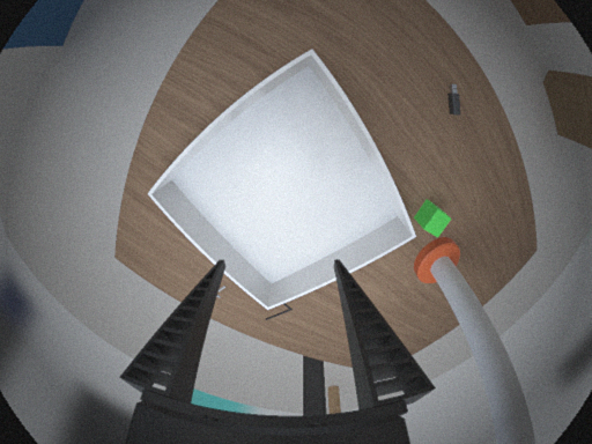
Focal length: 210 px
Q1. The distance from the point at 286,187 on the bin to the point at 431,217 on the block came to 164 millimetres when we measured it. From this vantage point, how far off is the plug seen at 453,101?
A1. 152 millimetres.

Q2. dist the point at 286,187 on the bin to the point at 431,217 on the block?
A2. 164 millimetres.

